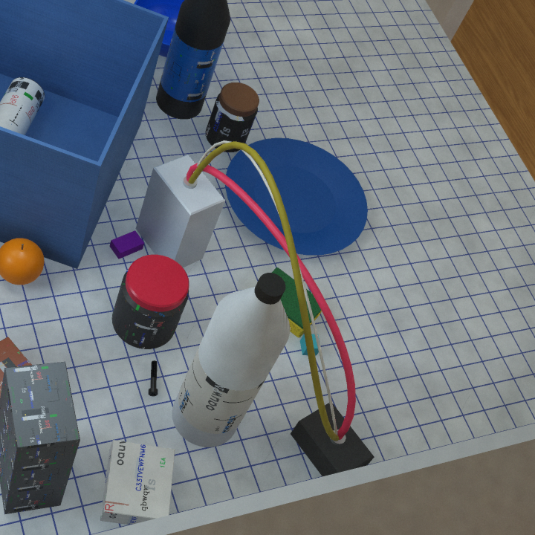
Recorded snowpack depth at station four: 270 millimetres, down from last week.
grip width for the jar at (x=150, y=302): 84 millimetres
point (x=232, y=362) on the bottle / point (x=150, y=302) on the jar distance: 185 millimetres
